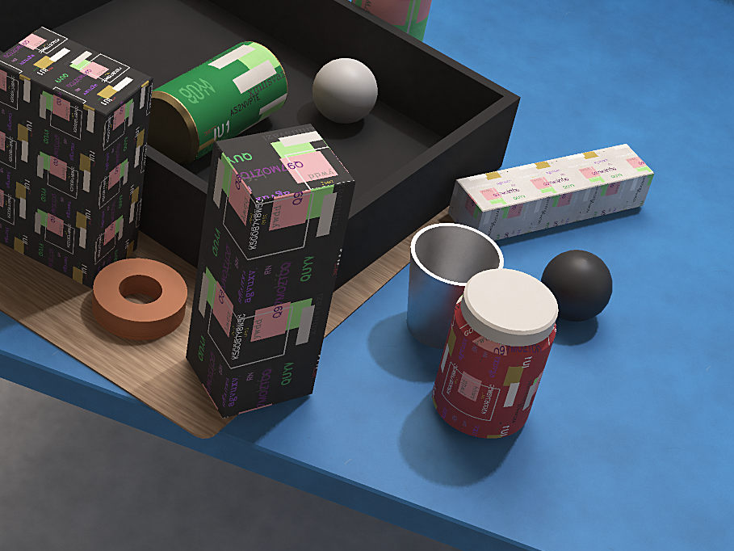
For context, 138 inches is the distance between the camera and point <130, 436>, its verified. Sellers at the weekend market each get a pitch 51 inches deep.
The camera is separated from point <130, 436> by 138 inches.
